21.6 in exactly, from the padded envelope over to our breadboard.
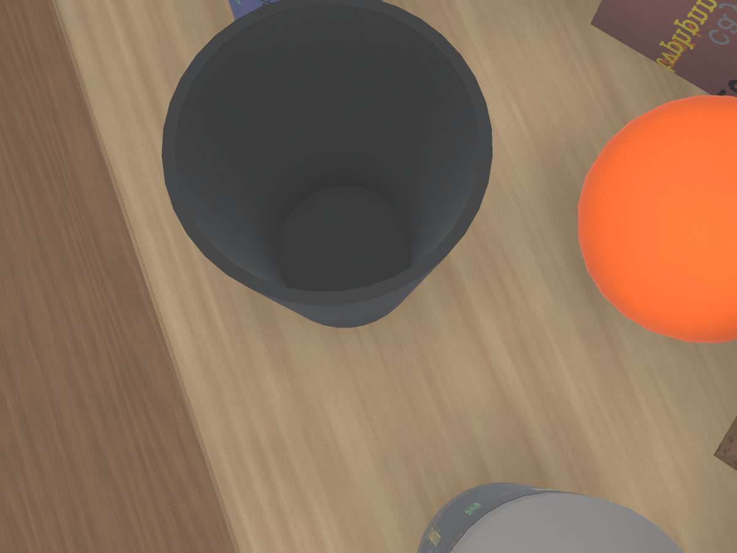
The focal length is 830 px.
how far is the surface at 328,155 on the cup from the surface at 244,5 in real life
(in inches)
2.1
